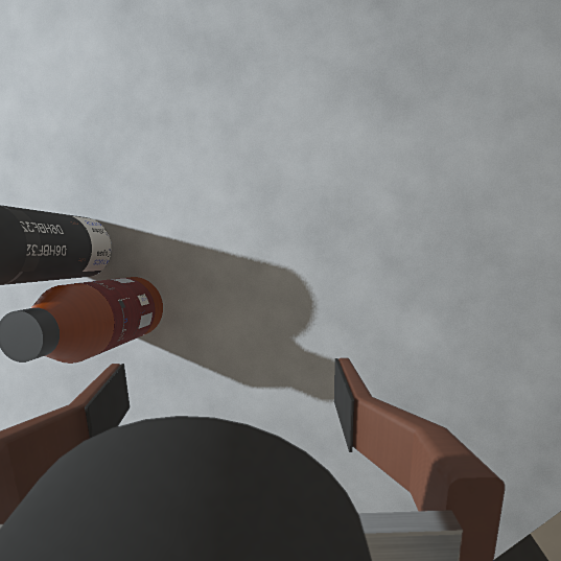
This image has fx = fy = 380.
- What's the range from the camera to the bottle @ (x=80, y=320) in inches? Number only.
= 9.3
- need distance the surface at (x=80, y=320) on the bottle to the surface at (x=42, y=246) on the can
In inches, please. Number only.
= 2.4
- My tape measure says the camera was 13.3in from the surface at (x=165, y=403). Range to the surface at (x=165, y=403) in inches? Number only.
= 13.3
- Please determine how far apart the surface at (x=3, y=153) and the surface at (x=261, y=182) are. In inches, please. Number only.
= 9.6
